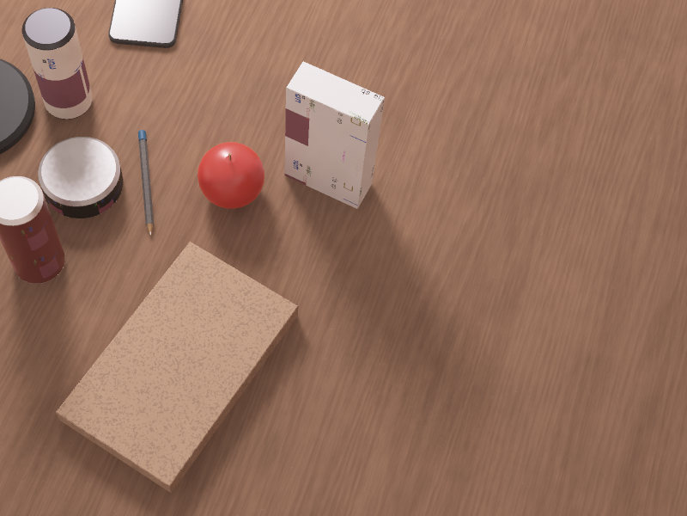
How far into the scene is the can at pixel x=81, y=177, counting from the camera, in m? About 1.203 meters
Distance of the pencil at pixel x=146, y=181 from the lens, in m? About 1.236 meters
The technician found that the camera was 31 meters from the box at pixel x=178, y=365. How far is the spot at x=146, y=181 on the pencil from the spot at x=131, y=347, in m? About 0.199 meters
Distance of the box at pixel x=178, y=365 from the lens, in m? Roughly 1.127 meters. The 31 meters figure must have the wrong number or unit.
